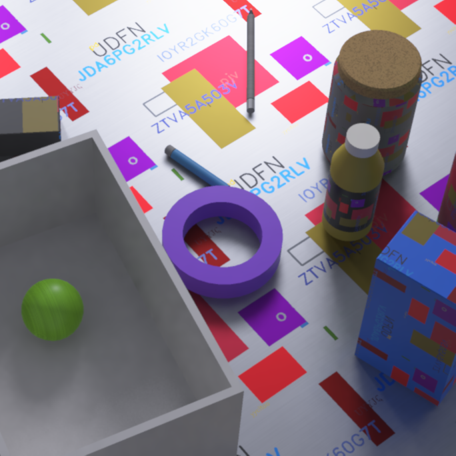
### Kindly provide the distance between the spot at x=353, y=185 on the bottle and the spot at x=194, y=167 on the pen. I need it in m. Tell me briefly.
Looks like 0.18 m.

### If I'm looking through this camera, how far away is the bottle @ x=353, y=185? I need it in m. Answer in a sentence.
The bottle @ x=353, y=185 sits about 1.34 m away.

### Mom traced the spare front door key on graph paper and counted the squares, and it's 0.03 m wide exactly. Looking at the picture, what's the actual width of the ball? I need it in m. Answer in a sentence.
That'd be about 0.06 m.

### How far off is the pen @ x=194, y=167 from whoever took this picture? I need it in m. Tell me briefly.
Looks like 1.45 m.

